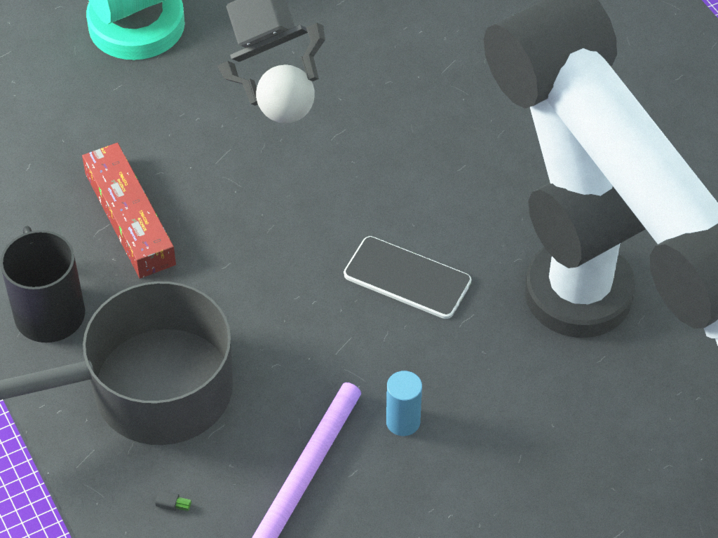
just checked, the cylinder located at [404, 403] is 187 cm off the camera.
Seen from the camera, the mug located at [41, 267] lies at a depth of 200 cm.
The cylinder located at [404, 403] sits 187 cm from the camera.
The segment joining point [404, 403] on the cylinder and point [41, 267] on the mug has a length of 43 cm.
